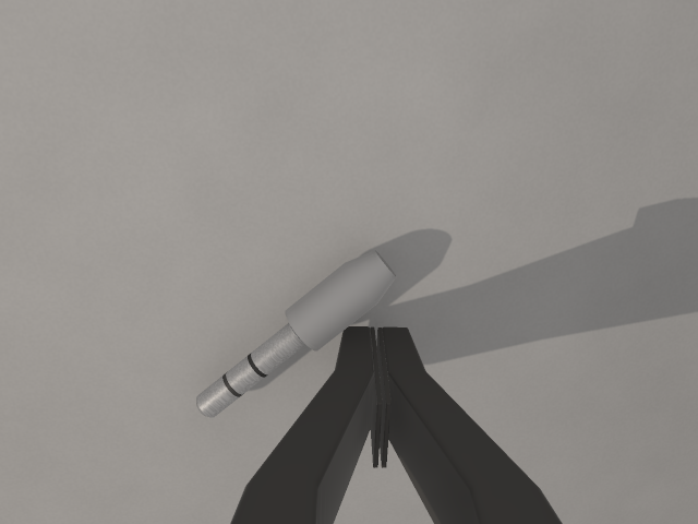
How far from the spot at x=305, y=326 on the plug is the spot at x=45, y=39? 74 millimetres
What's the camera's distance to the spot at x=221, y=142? 118 millimetres
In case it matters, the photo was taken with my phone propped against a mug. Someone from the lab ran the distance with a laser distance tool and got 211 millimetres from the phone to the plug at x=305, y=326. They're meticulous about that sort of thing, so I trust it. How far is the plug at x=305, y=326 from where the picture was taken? 211 millimetres
